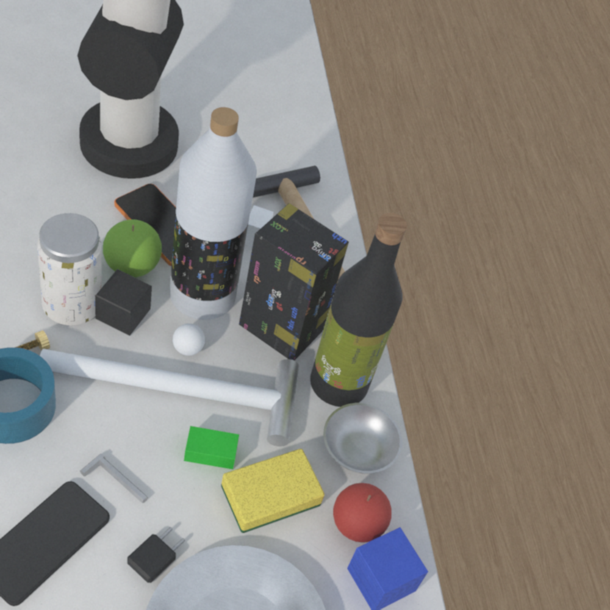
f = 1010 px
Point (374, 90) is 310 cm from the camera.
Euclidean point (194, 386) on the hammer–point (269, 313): 13 cm
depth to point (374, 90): 310 cm
